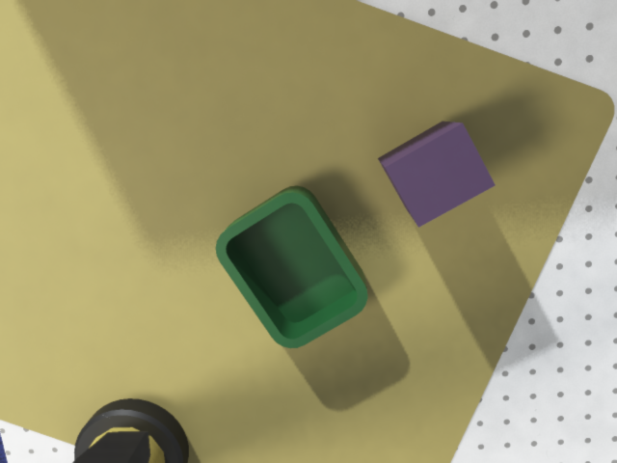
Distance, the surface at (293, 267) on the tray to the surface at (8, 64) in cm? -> 25.4 cm
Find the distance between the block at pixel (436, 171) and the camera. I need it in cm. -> 32.7 cm
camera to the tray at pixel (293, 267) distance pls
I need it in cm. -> 41 cm
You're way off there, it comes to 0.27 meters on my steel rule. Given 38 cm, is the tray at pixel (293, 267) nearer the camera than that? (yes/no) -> Yes
